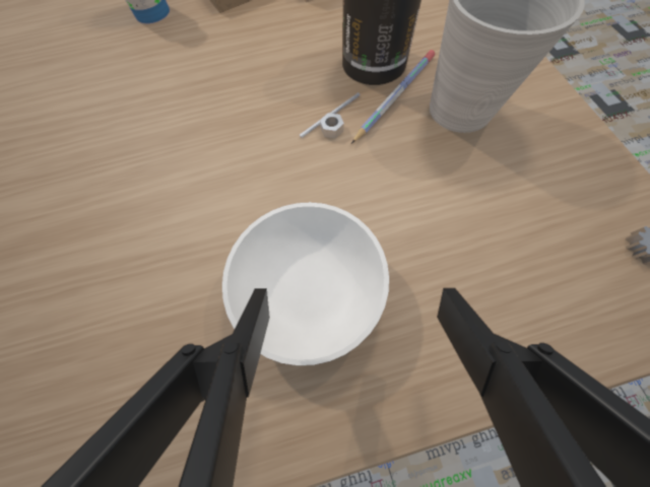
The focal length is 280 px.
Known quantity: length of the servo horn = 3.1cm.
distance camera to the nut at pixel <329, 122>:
26.6cm.
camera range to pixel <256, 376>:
18.9cm.
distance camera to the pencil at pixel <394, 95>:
27cm.
